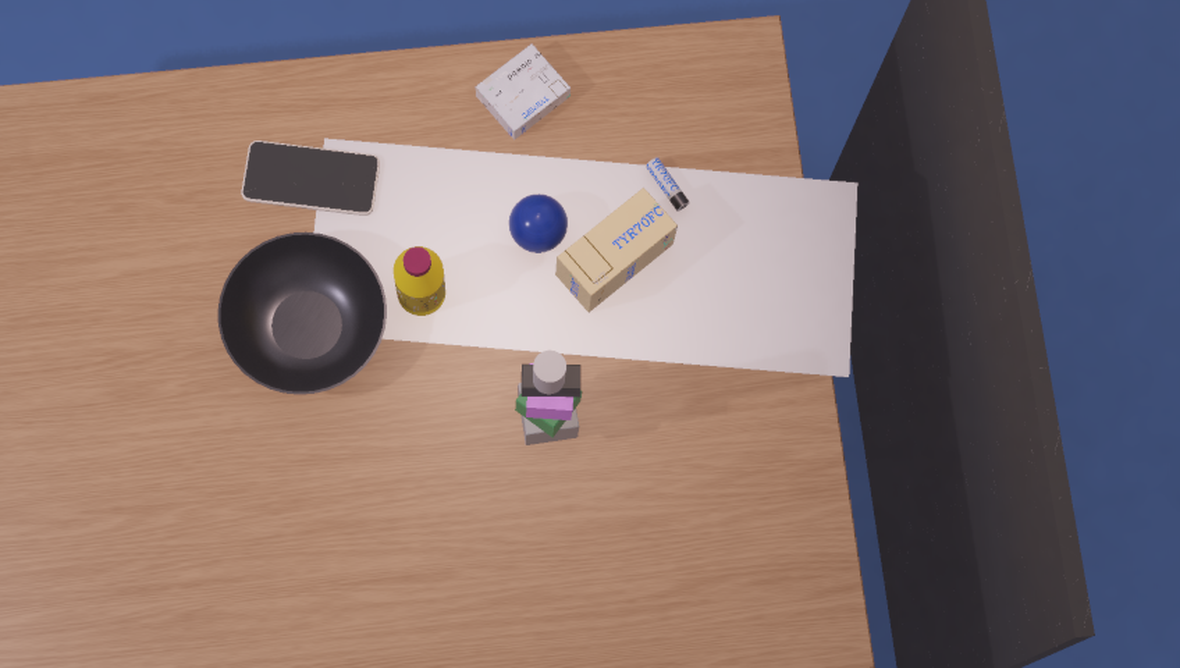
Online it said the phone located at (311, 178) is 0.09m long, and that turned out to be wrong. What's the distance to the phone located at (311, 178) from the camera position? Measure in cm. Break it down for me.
Actual size ≈ 15.0 cm
Opposite edges: (245, 170), (375, 186)
Size in the image = √((375 - 245)² + (186 - 170)²) = 131 px
Focal length ≈ 2130 px
Depth = focal length · actual size / size in the image = 2130 · 15.0 / 131 = 243.9 cm
